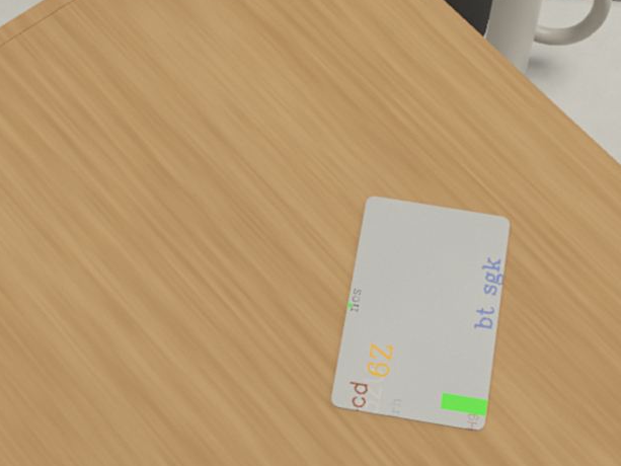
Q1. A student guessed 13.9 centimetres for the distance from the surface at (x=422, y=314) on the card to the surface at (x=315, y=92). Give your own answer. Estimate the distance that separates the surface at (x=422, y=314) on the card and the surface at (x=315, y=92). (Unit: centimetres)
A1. 10.3

